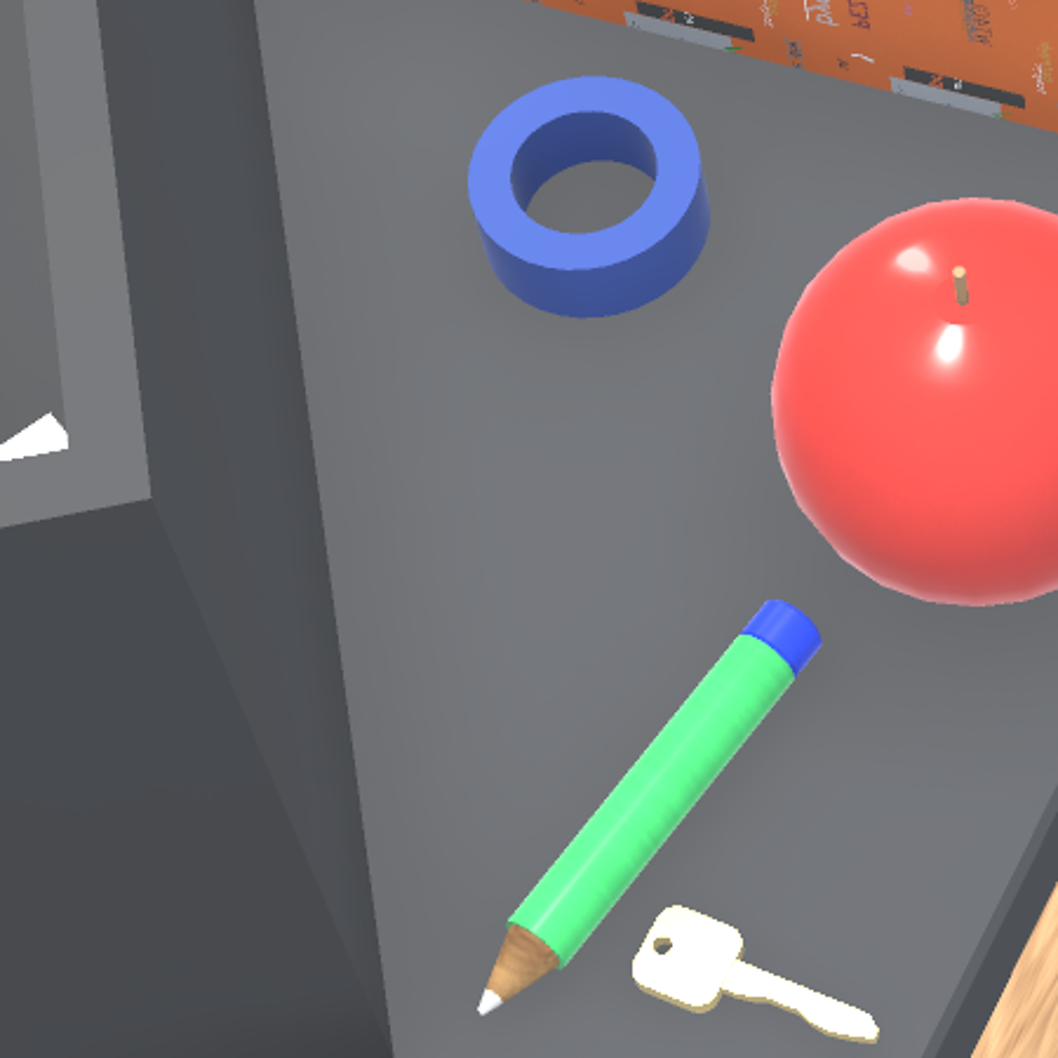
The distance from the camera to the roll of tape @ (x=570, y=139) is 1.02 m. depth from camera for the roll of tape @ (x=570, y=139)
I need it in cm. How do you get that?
Distance = 102.0 cm (from the question)
There's nothing to calculate: the depth is 102.0 cm.
